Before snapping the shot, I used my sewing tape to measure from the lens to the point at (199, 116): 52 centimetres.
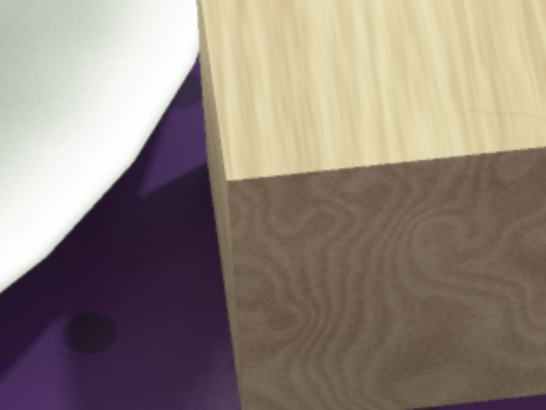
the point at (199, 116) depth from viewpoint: 52 centimetres.
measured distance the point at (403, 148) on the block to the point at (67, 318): 6 centimetres.
